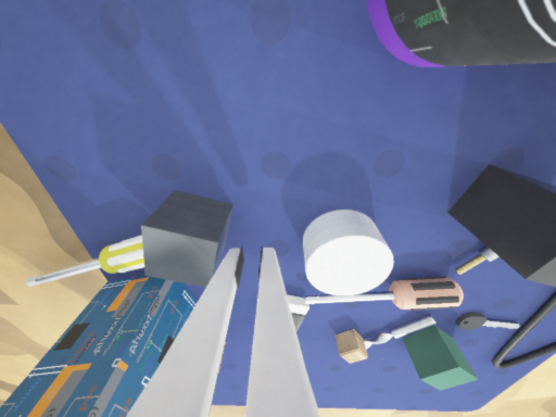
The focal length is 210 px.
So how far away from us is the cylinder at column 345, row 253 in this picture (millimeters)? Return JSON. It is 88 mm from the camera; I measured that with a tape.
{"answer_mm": 88}
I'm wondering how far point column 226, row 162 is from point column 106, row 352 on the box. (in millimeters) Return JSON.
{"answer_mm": 93}
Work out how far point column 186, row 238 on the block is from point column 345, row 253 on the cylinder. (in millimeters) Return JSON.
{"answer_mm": 62}
